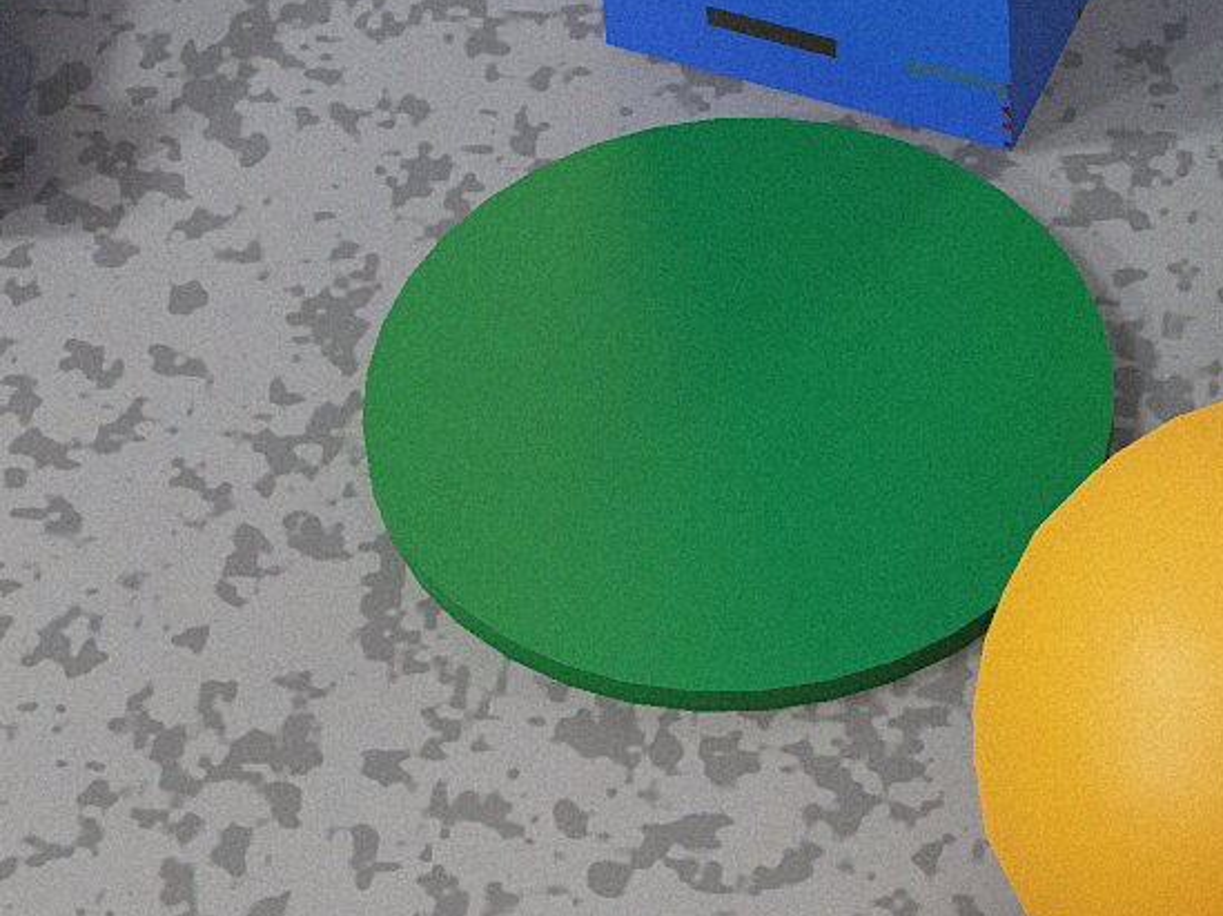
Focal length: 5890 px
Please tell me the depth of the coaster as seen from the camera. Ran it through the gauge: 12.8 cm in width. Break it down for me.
Real span ≈ 12.8 cm (given)
Edge pixels: (364, 414), (1112, 414)
Apparent span = 1112 − 364 = 748 px
Depth = focal length × real span ÷ apparent span = 5890 × 12.8 ÷ 748 = 100.8 cm
